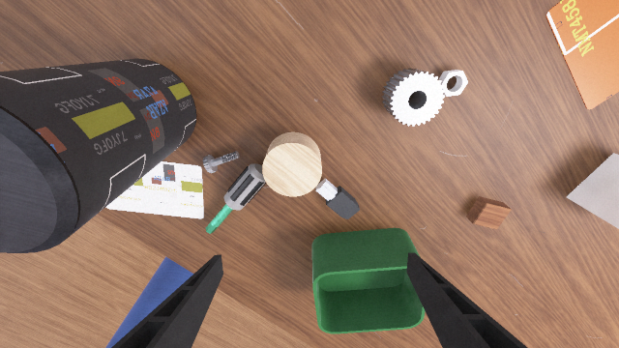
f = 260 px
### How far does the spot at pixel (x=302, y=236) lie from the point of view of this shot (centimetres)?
25.3 cm

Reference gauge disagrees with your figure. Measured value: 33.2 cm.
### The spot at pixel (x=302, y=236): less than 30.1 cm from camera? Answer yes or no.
No

